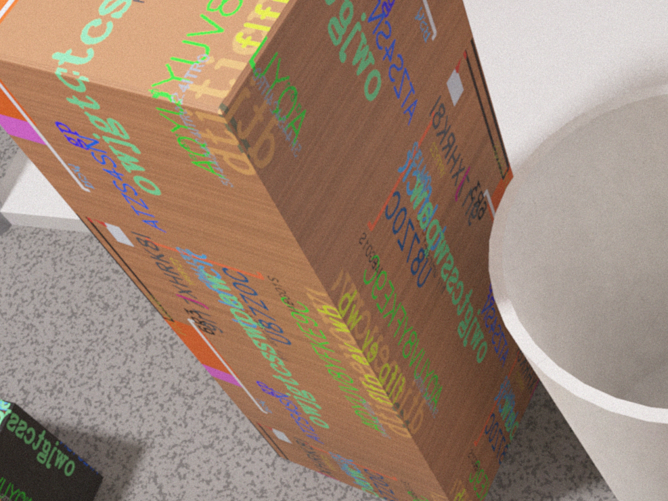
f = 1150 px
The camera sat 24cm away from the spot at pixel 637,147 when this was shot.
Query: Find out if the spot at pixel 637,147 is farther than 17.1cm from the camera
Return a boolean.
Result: true
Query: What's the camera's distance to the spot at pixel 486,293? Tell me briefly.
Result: The spot at pixel 486,293 has a depth from the camera of 26cm.
